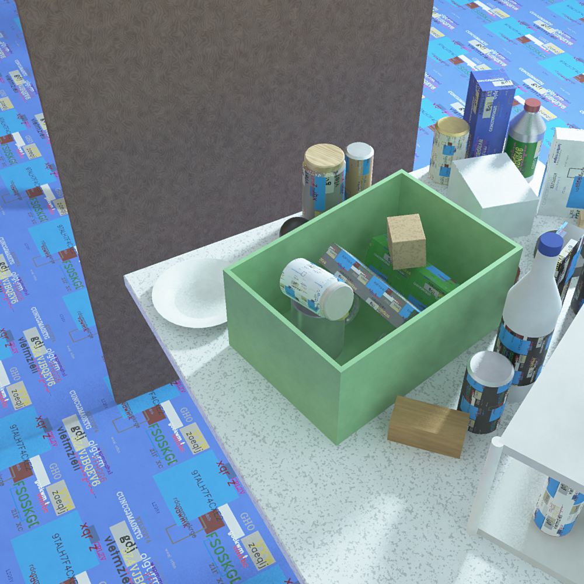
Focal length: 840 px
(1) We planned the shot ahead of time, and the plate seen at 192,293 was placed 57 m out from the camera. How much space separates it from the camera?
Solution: That 57 m doesn't fit this picture. I'd estimate 57.4 inches.
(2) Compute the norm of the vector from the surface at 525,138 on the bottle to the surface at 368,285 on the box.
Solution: 20.9 inches
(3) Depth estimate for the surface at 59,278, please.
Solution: 100.5 inches
